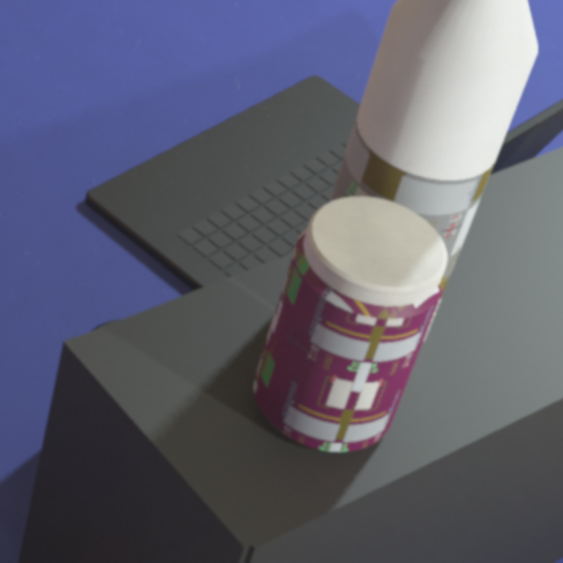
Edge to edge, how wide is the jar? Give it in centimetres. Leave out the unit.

8.5

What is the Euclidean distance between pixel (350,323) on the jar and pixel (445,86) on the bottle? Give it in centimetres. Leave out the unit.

14.6

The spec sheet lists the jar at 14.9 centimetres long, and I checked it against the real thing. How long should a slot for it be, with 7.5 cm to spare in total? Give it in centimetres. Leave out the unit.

22.4

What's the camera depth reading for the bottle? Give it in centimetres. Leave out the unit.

99.9

